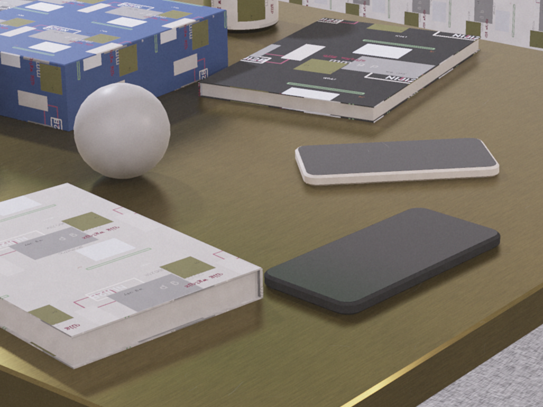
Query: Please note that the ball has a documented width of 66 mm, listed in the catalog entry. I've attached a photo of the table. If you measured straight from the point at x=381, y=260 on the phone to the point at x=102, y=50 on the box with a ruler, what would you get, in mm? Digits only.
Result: 379
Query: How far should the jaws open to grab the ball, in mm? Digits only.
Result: 66
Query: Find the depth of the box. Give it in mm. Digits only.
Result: 1268
